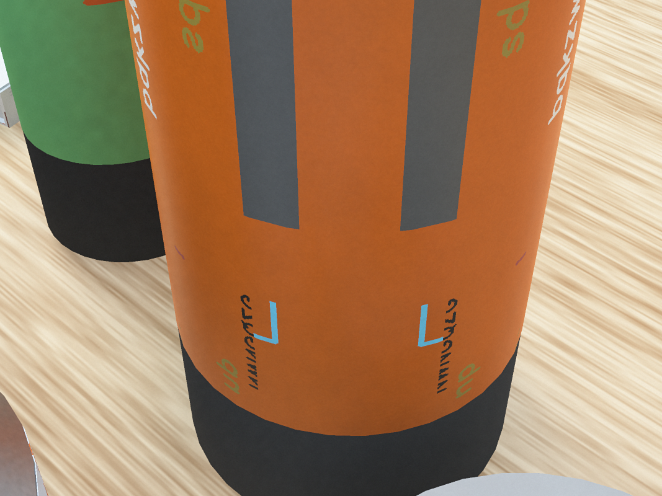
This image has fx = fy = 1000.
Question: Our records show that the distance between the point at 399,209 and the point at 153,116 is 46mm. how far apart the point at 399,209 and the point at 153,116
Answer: From what you told me, 46mm.

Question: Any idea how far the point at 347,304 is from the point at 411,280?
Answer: It comes to 12mm.

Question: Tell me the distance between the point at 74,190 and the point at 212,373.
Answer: Straight line: 91mm.

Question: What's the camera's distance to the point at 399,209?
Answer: That's 160mm.

